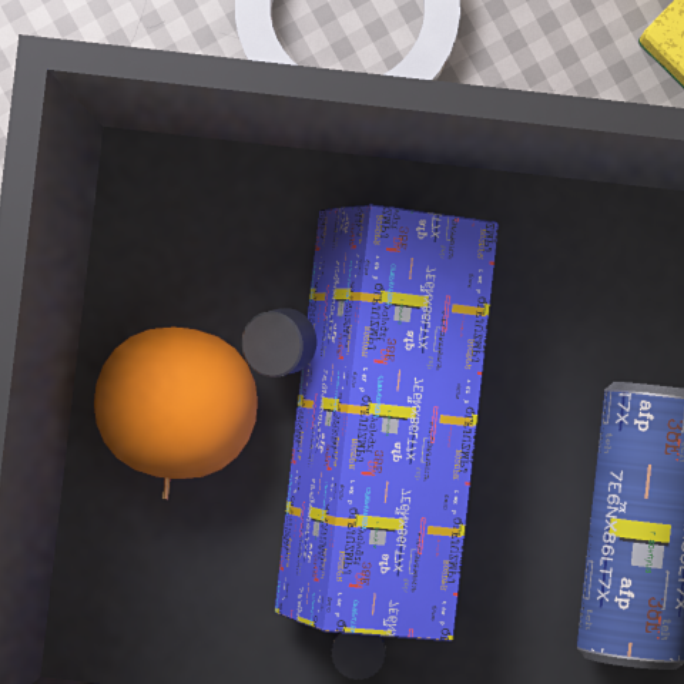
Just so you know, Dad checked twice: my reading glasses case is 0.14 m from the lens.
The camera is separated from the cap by 1.25 m.
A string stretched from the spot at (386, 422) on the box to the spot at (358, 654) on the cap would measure 0.13 m.
